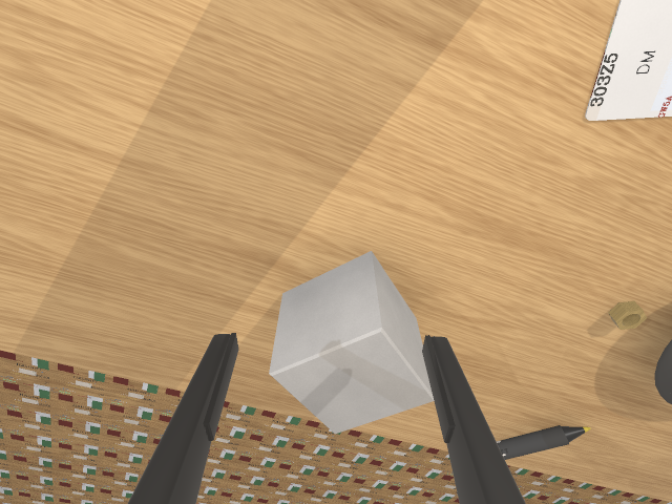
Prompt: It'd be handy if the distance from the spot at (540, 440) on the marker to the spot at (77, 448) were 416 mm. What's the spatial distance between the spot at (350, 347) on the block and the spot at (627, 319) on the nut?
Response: 194 mm

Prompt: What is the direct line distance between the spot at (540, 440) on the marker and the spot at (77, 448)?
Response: 2266 mm

